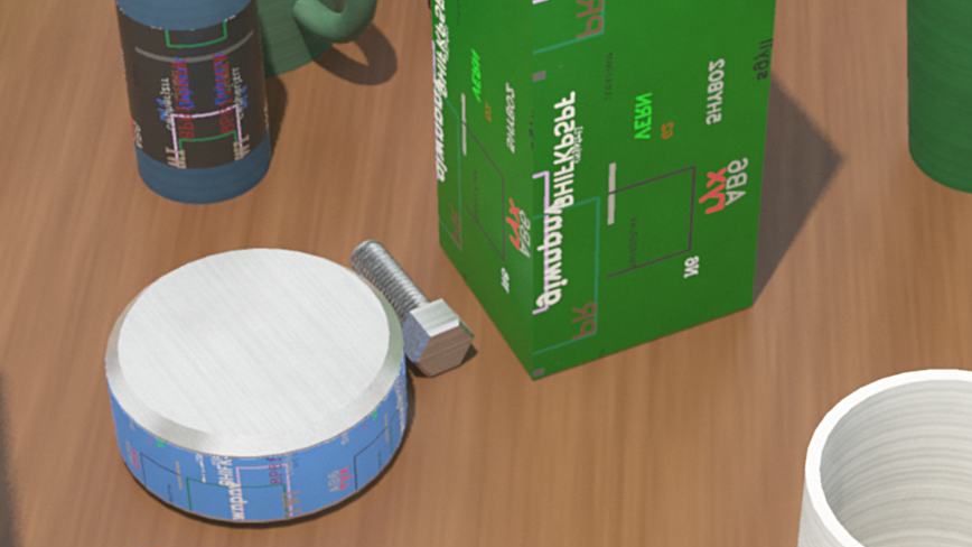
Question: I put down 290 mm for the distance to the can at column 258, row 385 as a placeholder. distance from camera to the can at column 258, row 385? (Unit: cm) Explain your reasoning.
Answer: Physical size ≈ 8.3 cm
Edges: (111, 401), (404, 369)
Size in the image = √((404 − 111)² + (401 − 369)²) = 295 px
Focal length ≈ 2700 px
Distance from the camera = focal length × physical size ÷ size in the image = 2700 × 8.3 ÷ 295 = 76.0 cm
